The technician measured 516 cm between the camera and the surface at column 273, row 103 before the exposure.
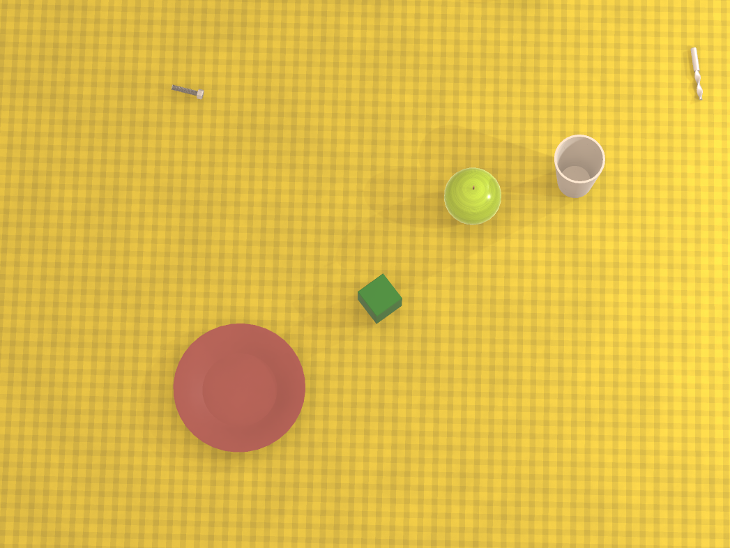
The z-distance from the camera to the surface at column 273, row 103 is 516 cm.
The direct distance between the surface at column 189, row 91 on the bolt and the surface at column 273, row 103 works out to 14 cm.
